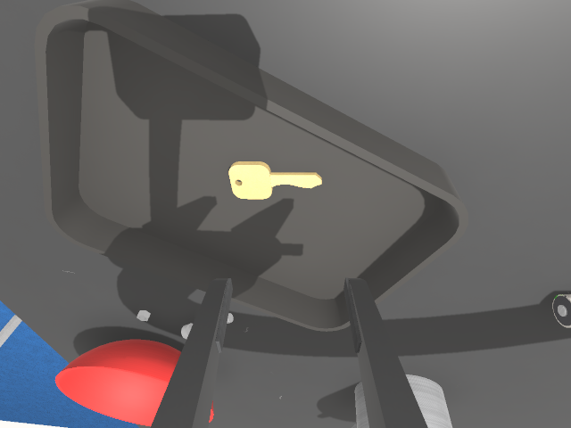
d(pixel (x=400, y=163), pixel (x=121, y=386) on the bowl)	38.5 cm
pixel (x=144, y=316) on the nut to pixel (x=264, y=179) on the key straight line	19.1 cm
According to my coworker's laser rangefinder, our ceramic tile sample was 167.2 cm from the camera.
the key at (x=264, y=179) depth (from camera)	16.7 cm
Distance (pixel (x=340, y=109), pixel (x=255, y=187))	6 cm
